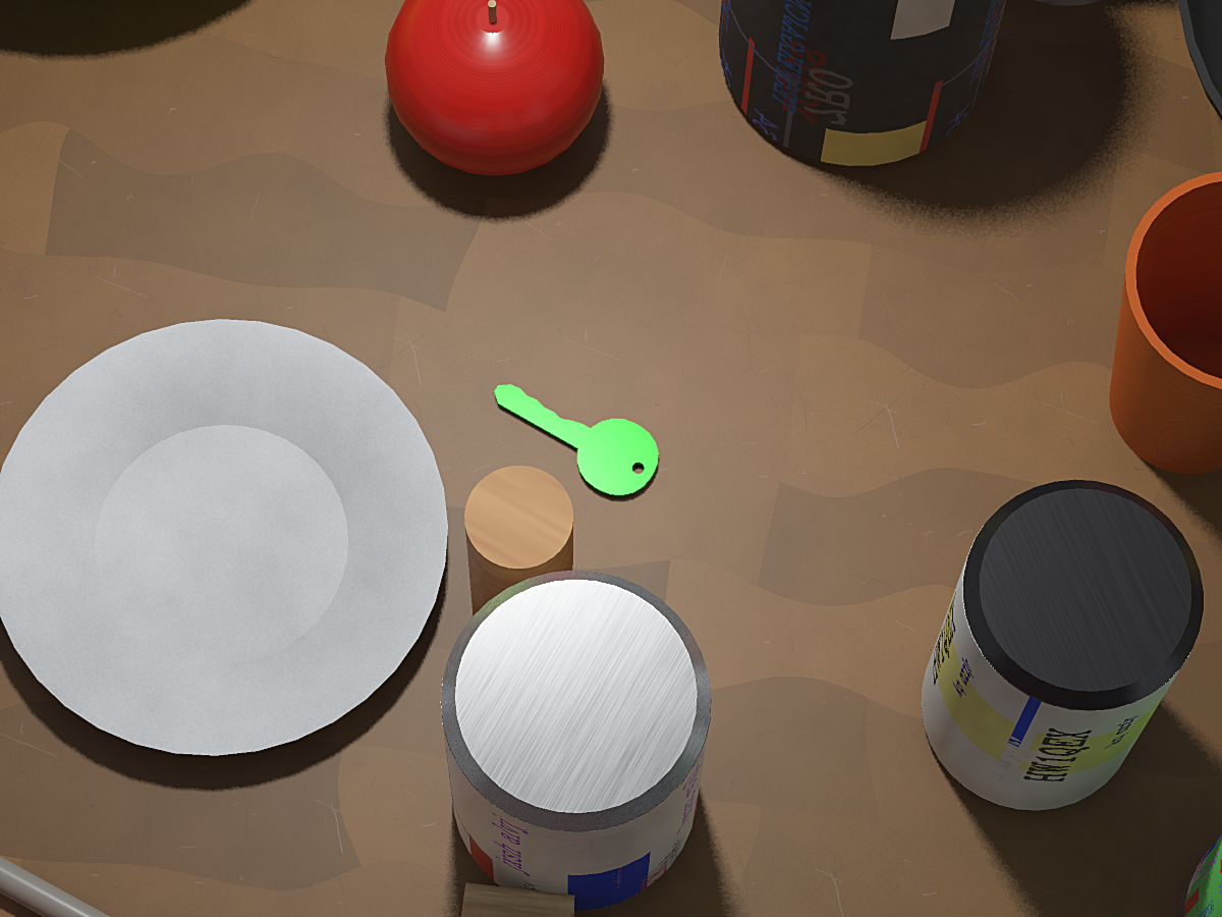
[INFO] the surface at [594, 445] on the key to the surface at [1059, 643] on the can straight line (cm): 20
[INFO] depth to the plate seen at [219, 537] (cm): 104
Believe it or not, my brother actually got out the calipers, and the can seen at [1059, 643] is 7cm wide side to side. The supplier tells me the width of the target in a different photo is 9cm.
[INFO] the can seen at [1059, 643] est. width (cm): 7
